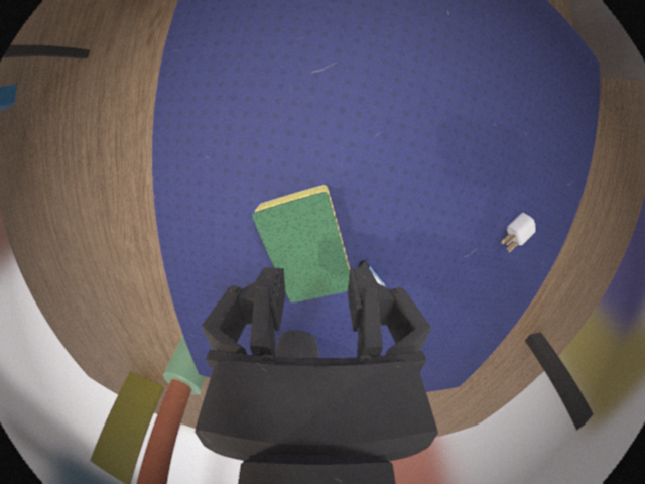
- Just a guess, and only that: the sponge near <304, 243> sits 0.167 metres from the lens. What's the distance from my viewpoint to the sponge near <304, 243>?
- 0.196 metres
